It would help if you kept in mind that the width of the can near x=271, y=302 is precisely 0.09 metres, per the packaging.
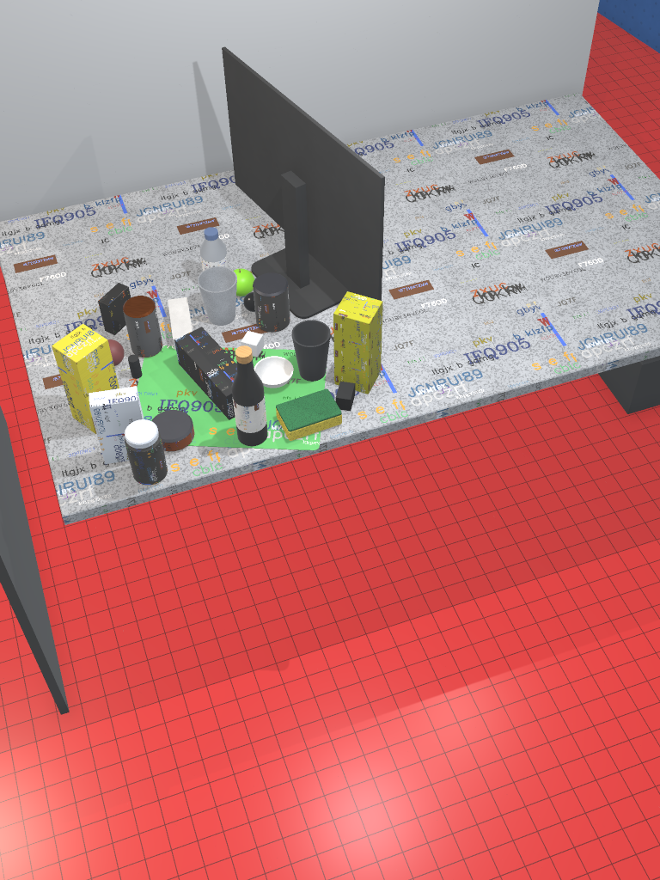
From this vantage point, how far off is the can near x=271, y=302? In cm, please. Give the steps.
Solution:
Real span = 9.0 cm (your figure)
Edges: (254, 304), (288, 300)
Apparent span = √((288 - 254)² + (304 - 300)²) = 34 px
Focal length ≈ 1070 px
Distance from the camera = focal length × real span / apparent span = 1070 × 9.0 / 34 = 283.2 cm
